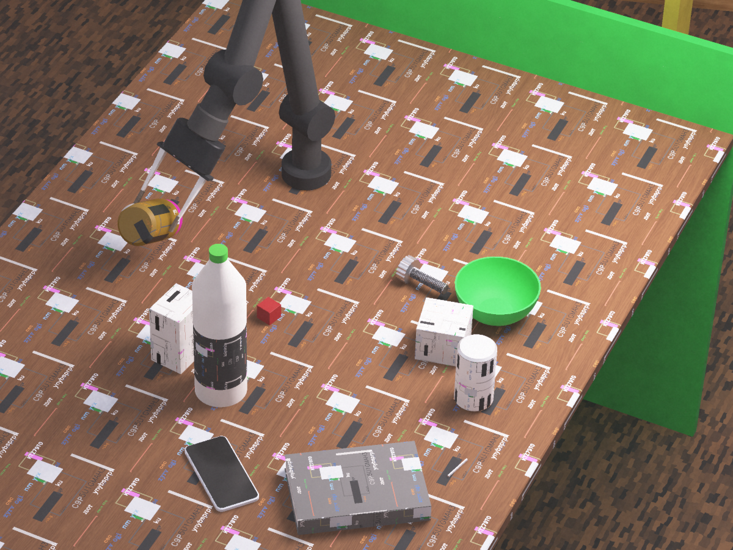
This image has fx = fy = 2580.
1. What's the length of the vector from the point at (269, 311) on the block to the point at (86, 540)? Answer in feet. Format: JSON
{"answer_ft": 1.9}
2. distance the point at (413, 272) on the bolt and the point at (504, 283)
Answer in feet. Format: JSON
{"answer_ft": 0.5}
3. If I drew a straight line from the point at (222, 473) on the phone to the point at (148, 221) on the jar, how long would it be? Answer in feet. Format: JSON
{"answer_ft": 1.6}
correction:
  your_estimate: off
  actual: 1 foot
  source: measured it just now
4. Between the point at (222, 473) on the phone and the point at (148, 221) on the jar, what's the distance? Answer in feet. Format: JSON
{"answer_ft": 1}
